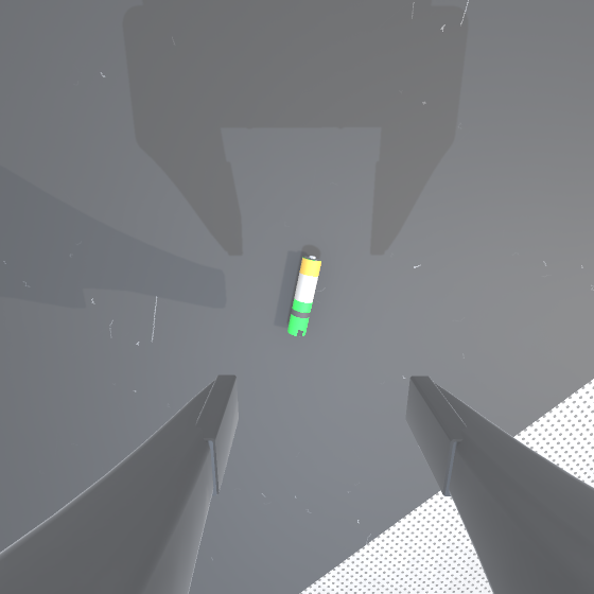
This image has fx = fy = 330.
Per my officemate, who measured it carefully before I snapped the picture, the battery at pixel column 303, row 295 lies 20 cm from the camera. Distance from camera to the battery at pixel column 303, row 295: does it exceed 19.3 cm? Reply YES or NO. YES
